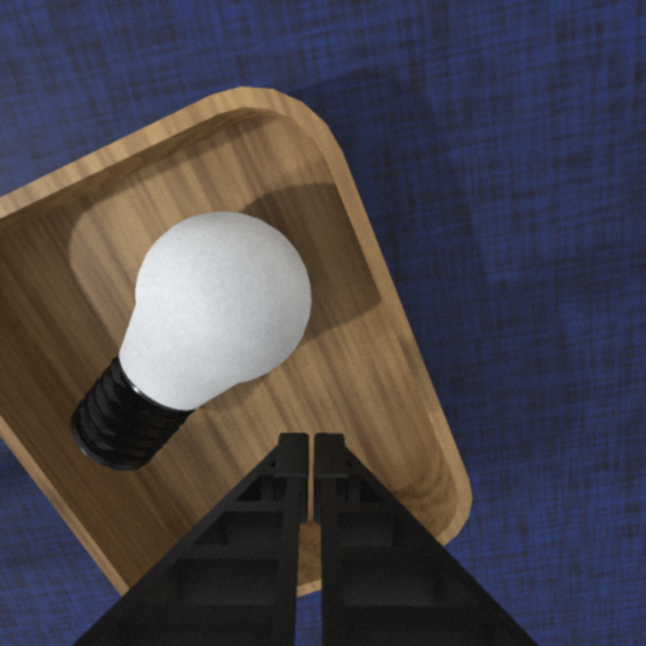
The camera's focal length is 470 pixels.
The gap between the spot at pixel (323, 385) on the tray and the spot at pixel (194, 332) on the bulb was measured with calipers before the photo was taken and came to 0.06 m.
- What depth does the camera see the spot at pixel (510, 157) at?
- 0.13 m.
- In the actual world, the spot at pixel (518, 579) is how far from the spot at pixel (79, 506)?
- 0.16 m.
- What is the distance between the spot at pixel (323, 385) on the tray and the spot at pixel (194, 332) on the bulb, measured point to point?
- 0.06 m.
